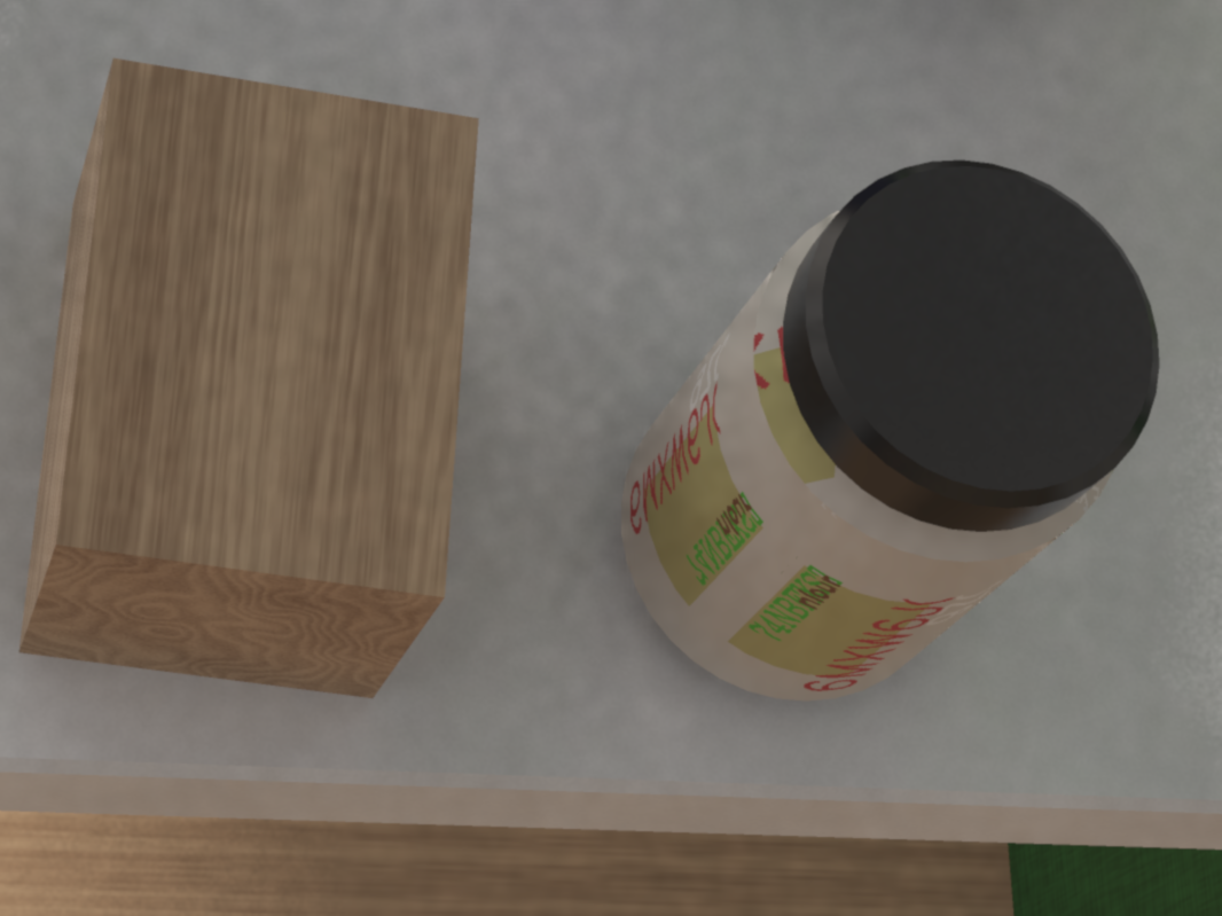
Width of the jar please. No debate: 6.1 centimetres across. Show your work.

Actual span = 6.1 cm (given)
So the width is 6.1 cm.
